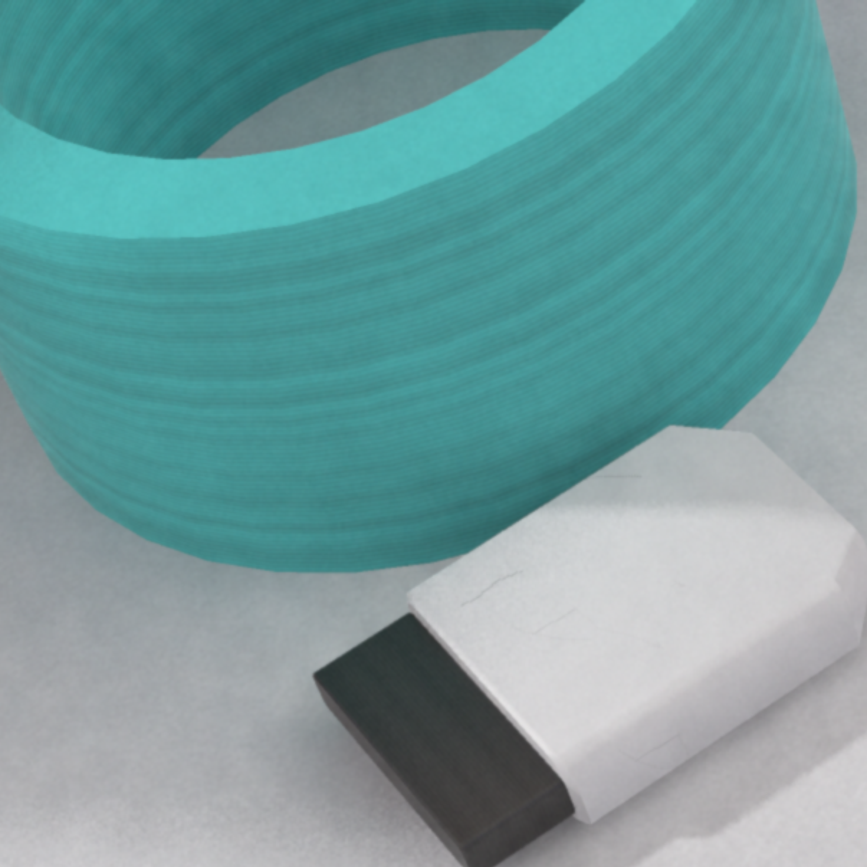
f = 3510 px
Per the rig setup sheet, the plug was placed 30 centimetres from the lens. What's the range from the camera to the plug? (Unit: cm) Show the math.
Distance from the camera ≈ 30.0 cm (your figure)
No estimate is needed, so the answer is 30.0 cm.
